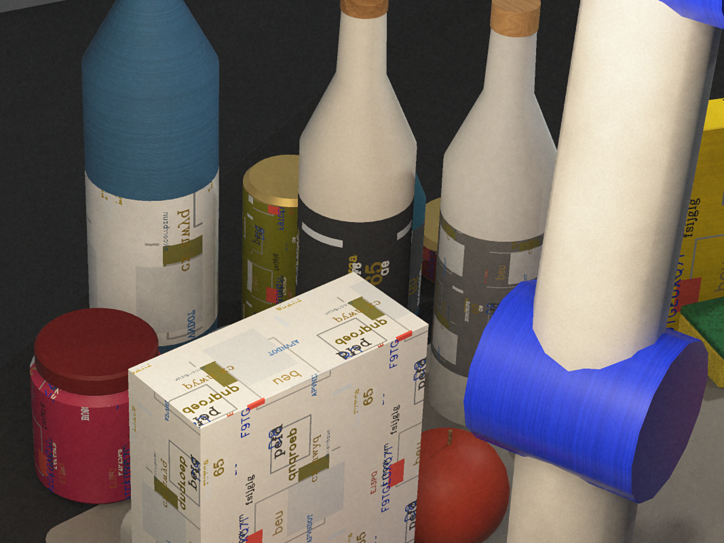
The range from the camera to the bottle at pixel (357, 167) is 1440 millimeters.
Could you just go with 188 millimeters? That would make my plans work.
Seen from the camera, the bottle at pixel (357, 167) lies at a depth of 1440 millimeters.
